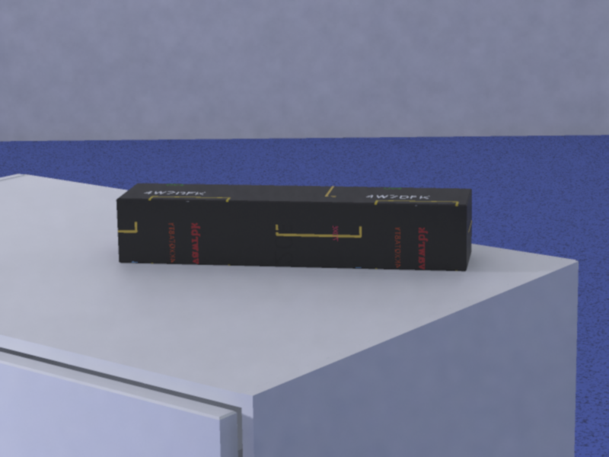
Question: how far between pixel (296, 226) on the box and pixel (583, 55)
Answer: The Euclidean distance from pixel (296, 226) on the box to pixel (583, 55) measures 3.786m.

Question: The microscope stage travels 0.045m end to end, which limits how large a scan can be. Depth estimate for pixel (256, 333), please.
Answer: The camera sees pixel (256, 333) at a depth of 0.827m.

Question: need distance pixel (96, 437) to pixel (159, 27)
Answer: The 3D distance between pixel (96, 437) and pixel (159, 27) comes to 3.93m.

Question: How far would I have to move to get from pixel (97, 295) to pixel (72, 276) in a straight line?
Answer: The vector from pixel (97, 295) to pixel (72, 276) has a length of 0.045m.

